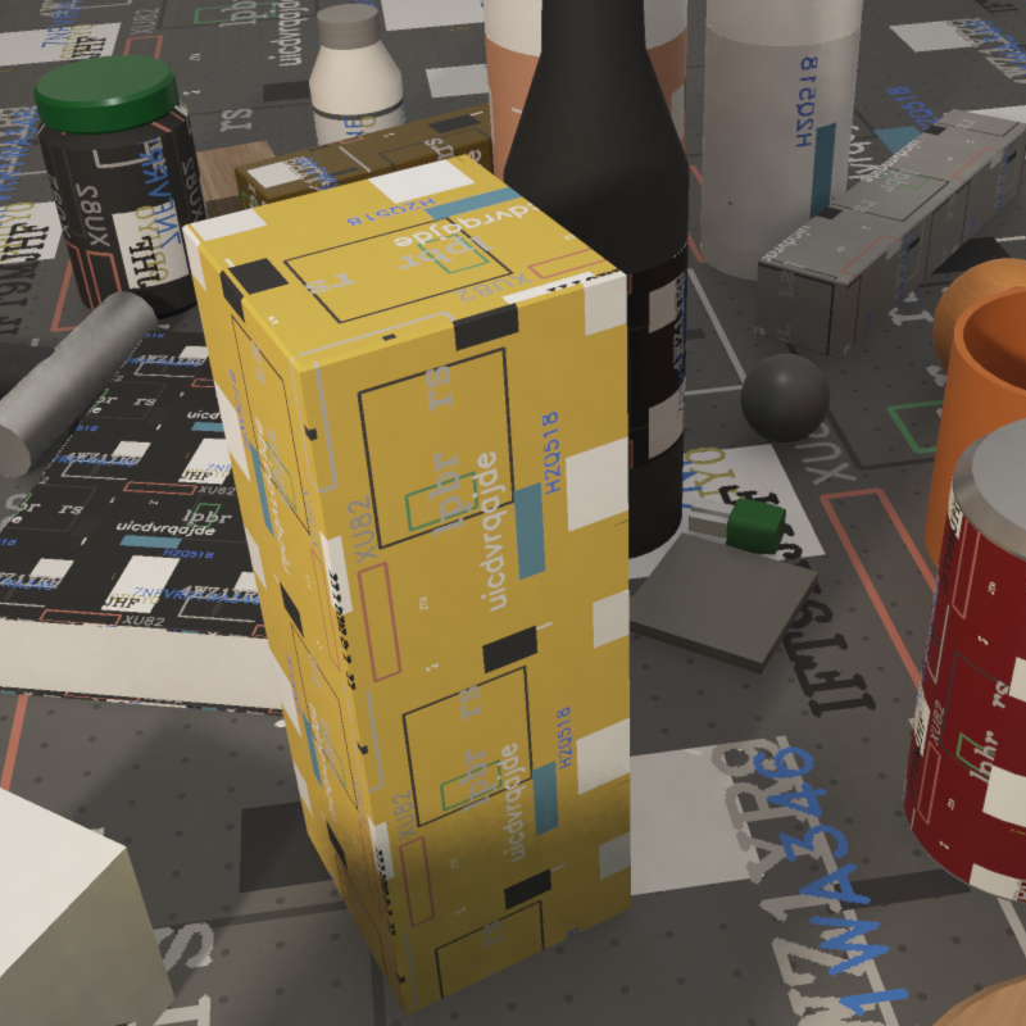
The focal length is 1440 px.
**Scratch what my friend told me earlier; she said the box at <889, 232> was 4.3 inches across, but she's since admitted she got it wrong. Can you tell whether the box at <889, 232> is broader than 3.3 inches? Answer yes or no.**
No

